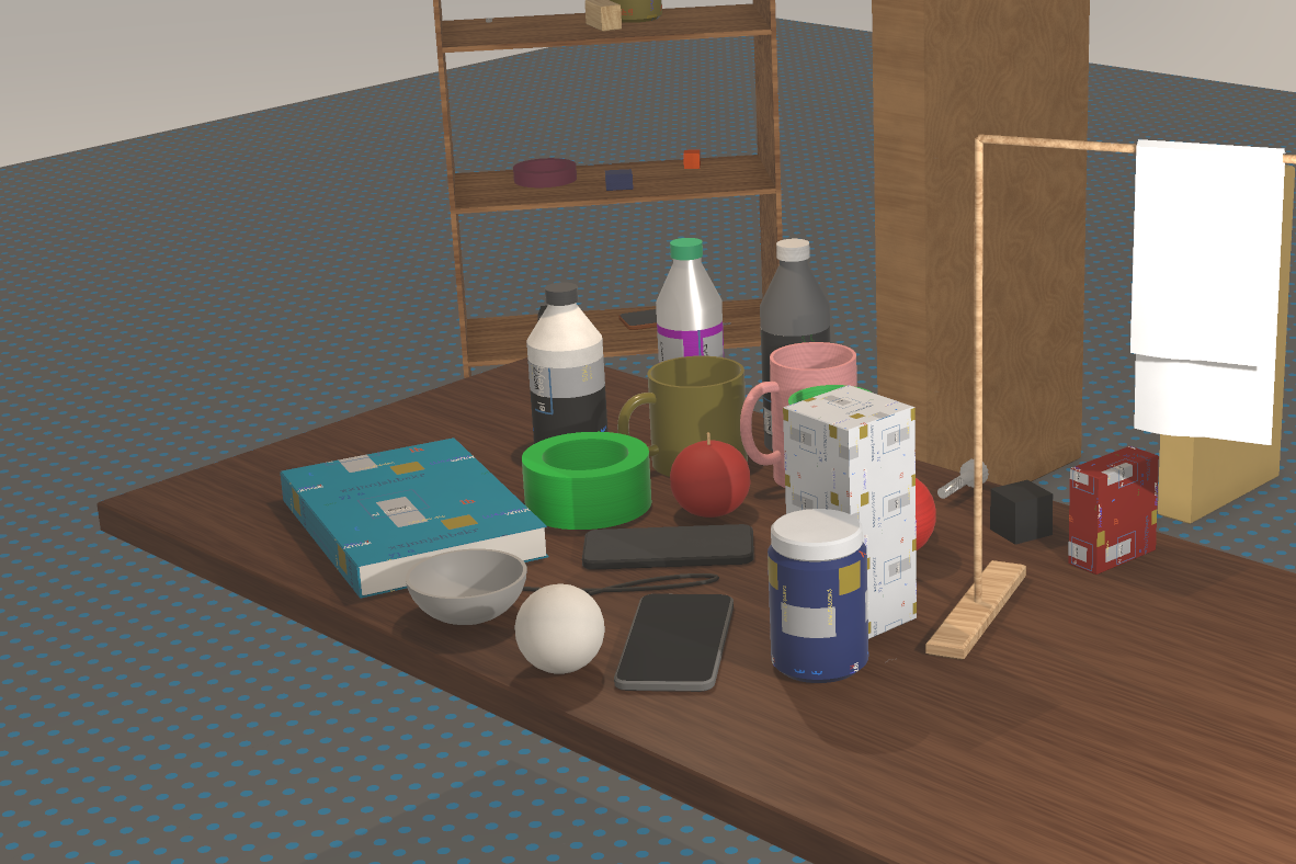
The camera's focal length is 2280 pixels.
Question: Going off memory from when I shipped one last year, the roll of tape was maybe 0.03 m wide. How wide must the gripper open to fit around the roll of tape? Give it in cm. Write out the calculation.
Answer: Distance from the camera ≈ 197.3 cm
Endpoints: (523, 484), (649, 477)
Size in pixels = sqrt((649 - 523)^2 + (484 - 477)^2) = 126 px
Physical size = distance from the camera * size in pixels / focal length = 197.3 * 126 / 2280 = 10.9 cm
